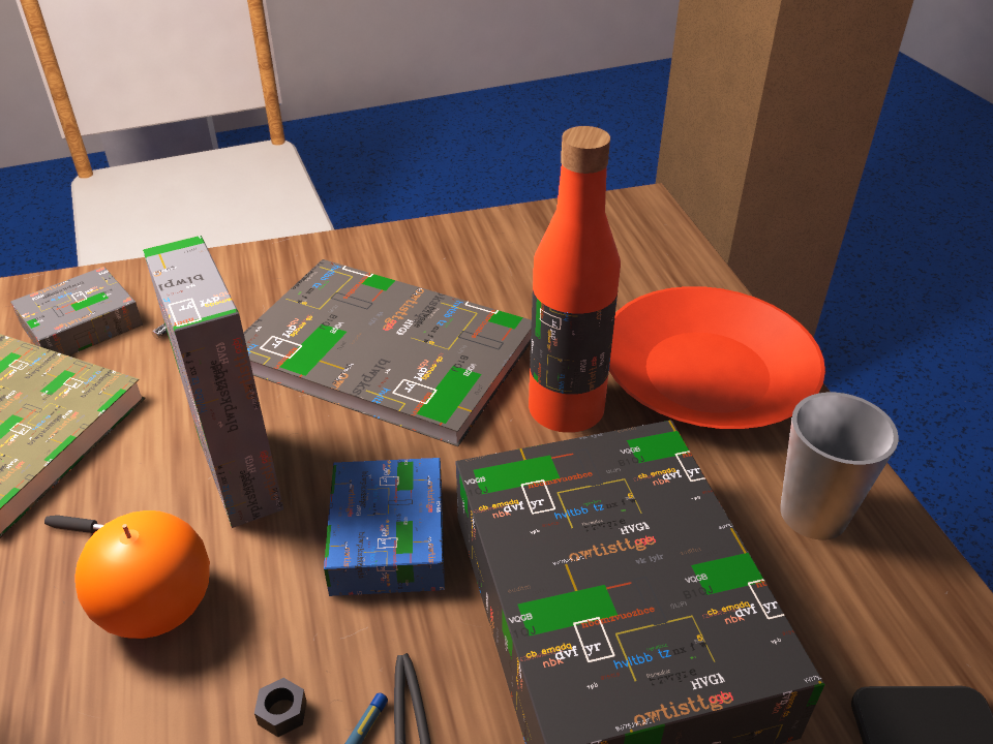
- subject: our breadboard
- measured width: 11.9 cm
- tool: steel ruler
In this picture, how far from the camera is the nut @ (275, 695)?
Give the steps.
True span ≈ 2.9 cm
Endpoints: (256, 718), (304, 695)
Span in pixels = √((304 - 256)² + (718 - 695)²) = 53 px
Focal length ≈ 930 px
Depth = focal length · true span / span in pixels = 930 · 2.9 / 53 = 50.9 cm
